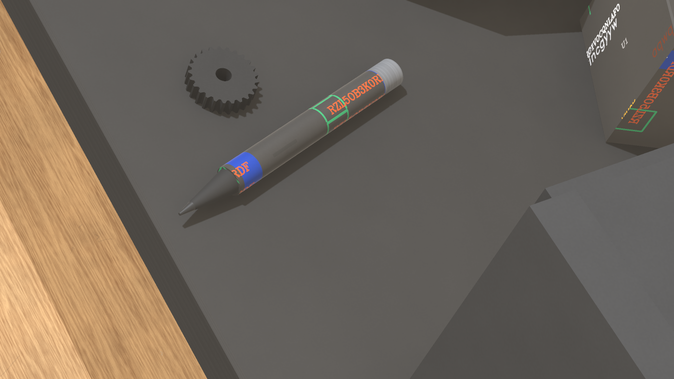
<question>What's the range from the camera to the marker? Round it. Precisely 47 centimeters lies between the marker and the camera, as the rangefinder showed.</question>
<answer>47 centimeters.</answer>
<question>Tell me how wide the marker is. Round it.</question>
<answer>Approx. 1 centimeter.</answer>
